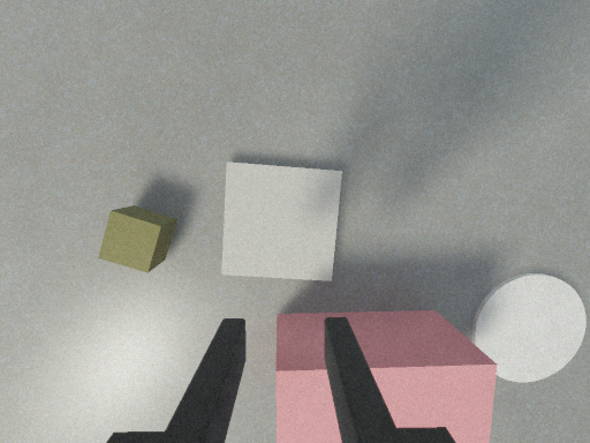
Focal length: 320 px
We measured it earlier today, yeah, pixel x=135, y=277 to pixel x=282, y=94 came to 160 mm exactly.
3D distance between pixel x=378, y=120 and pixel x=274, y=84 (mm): 72
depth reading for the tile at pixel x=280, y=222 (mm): 209
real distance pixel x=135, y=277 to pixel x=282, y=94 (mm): 160
